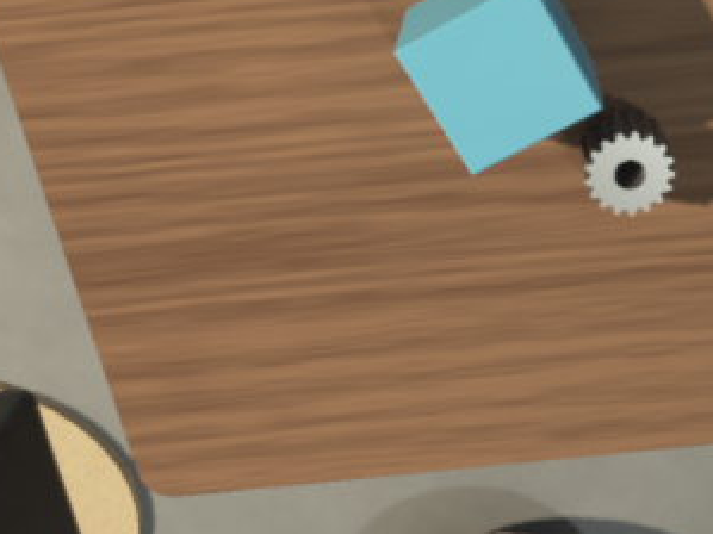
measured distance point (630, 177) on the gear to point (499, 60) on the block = 2.4 inches.
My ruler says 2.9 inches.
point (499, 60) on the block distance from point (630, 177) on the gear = 2.9 inches.
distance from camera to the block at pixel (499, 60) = 12.1 inches.
